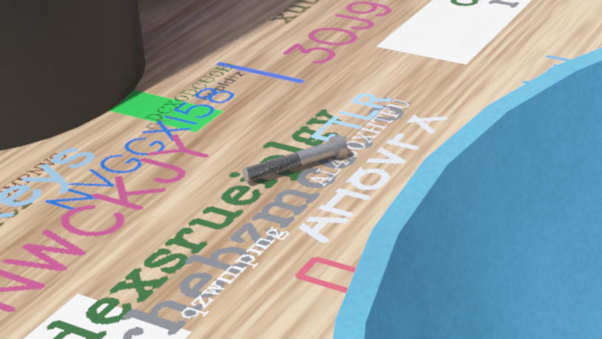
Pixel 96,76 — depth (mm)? 260
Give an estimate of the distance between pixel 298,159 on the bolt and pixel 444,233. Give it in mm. 103
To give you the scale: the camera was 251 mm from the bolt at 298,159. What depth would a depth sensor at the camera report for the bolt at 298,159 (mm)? 251
